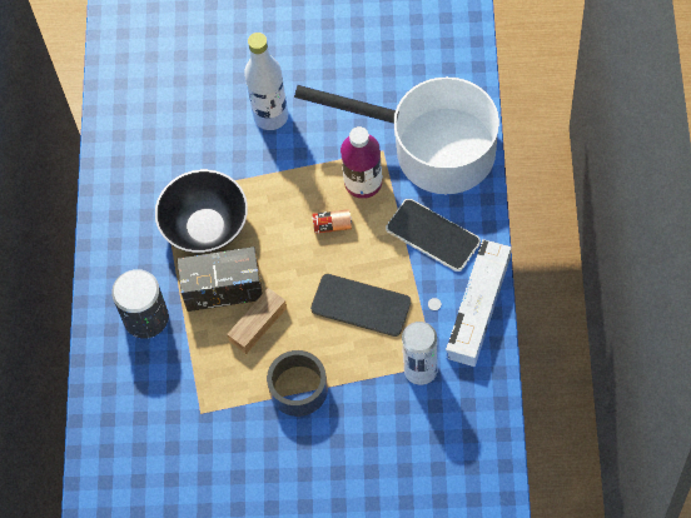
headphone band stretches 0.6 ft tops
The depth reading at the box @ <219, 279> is 8.9 ft.
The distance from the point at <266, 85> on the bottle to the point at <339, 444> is 1.9 ft.
